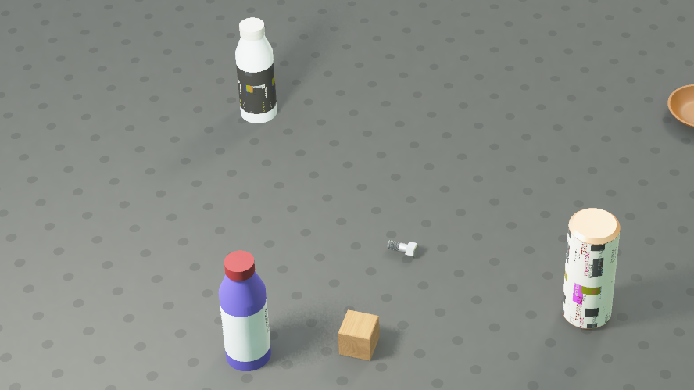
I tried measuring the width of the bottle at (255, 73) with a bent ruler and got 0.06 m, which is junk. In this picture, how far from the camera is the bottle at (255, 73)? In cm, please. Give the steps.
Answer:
Real span ≈ 4.6 cm
Endpoints: (236, 72), (274, 69)
Span in pixels = √((274 − 236)² + (72 − 69)²) = 38 px
Focal length ≈ 1520 px
Depth = focal length × real span ÷ span in pixels = 1520 × 4.6 ÷ 38 = 184.0 cm
